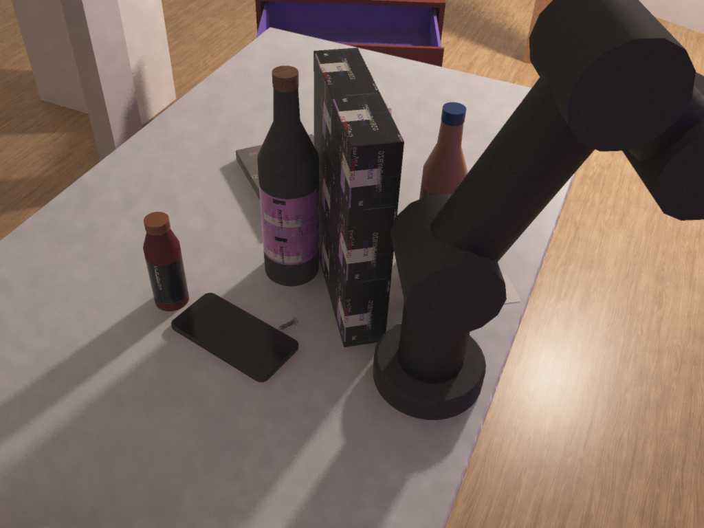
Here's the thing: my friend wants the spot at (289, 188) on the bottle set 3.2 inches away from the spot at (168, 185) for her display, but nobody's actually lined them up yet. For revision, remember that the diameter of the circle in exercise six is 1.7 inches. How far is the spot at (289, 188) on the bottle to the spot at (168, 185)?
13.8 inches
